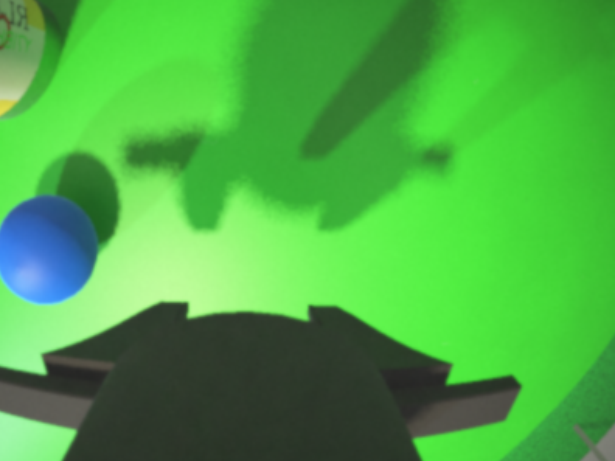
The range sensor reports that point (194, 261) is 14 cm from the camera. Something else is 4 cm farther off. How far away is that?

18 cm

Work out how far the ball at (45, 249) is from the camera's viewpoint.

Around 8.9 cm

